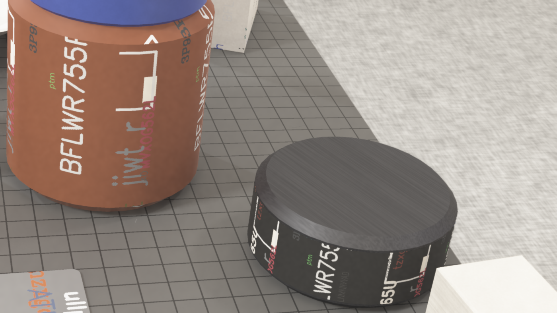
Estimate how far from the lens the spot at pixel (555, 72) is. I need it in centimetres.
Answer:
Approximately 275.2 cm.
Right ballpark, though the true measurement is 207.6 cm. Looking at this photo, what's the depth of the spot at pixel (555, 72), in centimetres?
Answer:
207.6 cm.
